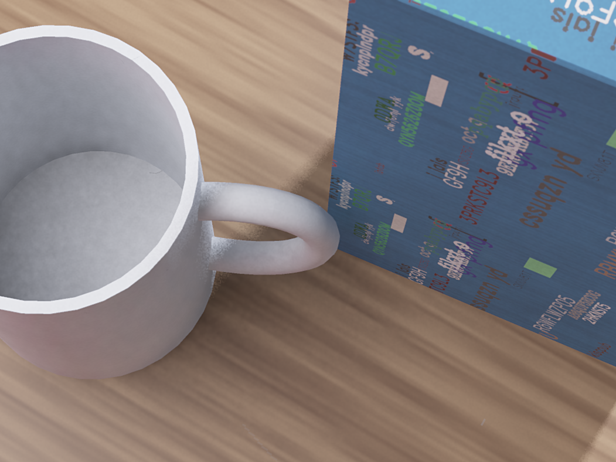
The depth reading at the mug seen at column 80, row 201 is 42.1cm.
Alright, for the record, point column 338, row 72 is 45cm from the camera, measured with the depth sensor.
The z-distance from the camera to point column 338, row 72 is 45cm.
